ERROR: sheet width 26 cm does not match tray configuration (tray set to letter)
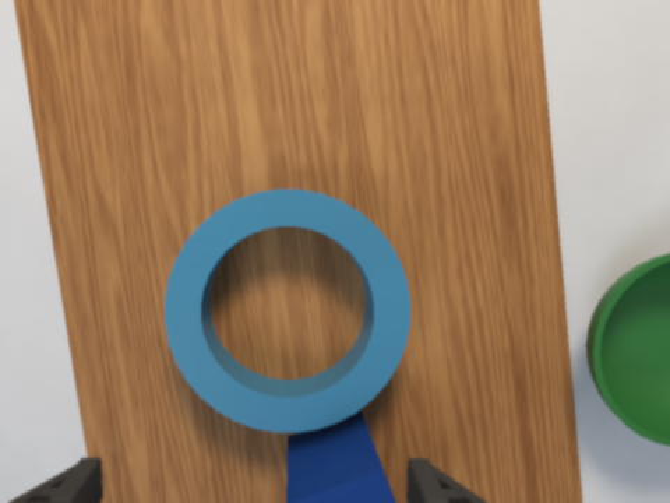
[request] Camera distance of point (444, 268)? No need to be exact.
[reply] About 24 cm.
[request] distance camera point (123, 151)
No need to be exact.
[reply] About 23 cm.
